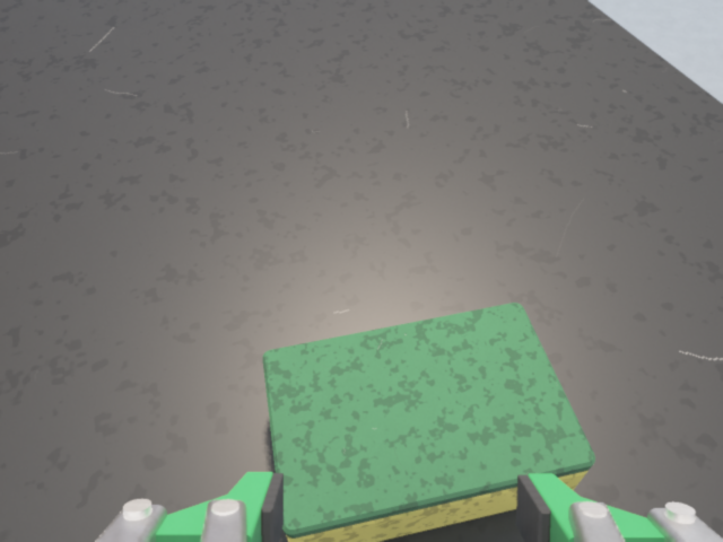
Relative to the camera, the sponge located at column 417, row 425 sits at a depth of 175 millimeters.
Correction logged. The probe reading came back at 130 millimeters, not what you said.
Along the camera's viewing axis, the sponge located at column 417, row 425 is 130 millimeters out.
